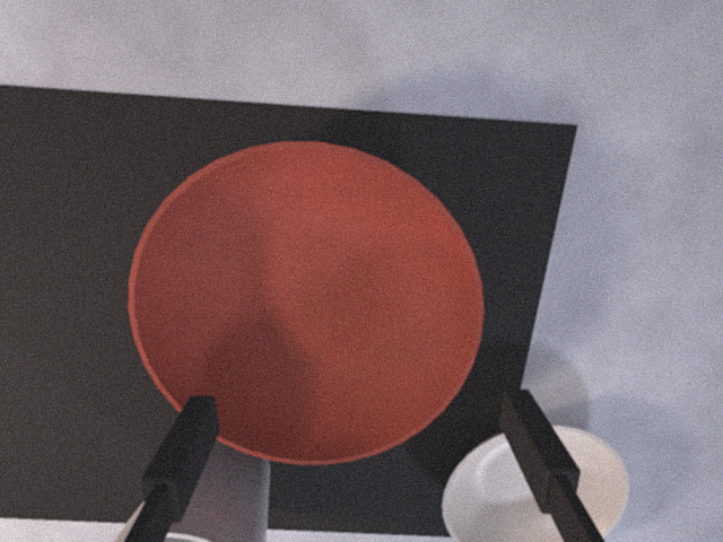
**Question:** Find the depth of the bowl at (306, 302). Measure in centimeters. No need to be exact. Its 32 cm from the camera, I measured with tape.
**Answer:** 32

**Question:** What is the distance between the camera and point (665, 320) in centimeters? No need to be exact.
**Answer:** 33

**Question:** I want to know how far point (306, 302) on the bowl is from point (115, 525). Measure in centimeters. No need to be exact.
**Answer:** 29

